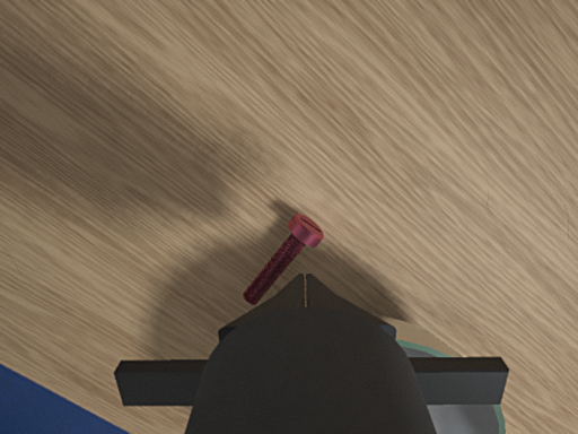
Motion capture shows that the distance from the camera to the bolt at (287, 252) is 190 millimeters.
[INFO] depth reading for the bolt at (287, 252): 190 millimeters
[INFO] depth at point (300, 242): 187 millimeters
